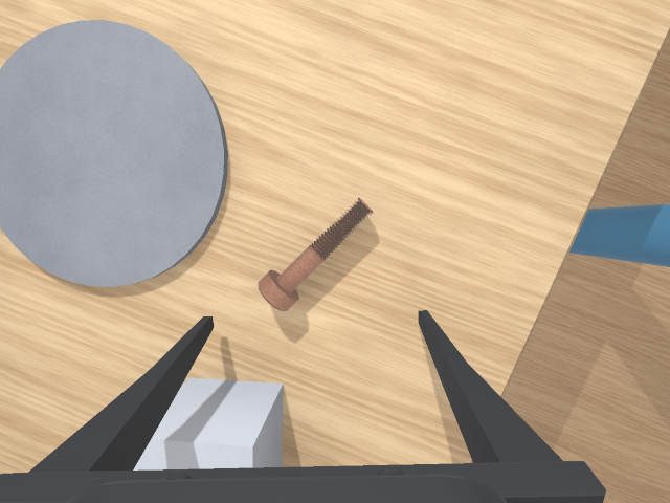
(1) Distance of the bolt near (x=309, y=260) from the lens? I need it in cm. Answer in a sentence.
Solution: It's about 11.9 centimeters away.
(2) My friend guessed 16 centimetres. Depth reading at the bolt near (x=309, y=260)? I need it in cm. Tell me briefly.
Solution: Estimated at 11.9 centimeters.
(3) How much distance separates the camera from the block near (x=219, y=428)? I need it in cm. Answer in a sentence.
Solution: Its depth is about 10.6 centimeters.
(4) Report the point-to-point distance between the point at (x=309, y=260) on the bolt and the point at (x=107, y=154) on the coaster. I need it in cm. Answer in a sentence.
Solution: My estimate is 8.8 centimeters.
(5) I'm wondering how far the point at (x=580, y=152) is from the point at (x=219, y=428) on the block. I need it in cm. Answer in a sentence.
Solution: My estimate is 15.4 centimeters.
